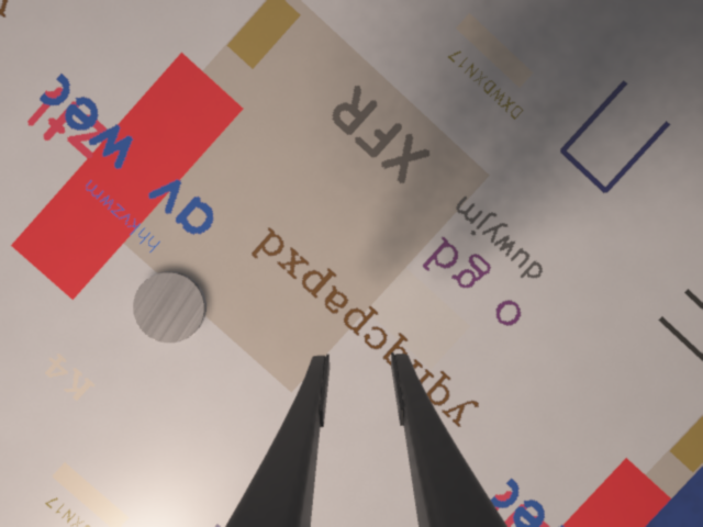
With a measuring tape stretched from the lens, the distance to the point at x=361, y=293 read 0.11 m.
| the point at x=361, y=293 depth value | 0.11 m |
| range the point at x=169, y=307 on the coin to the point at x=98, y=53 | 0.066 m |
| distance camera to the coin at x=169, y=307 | 0.108 m |
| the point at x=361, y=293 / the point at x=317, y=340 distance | 0.017 m |
